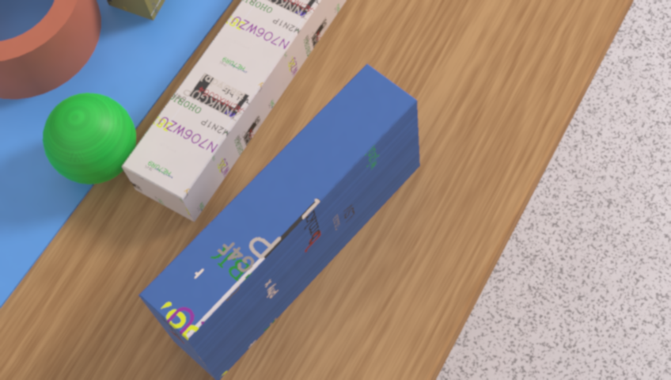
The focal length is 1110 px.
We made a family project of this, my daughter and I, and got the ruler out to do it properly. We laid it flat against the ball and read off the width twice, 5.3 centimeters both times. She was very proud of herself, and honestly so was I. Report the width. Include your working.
Physical size ≈ 5.3 cm, as given
Answer: 5.3 cm
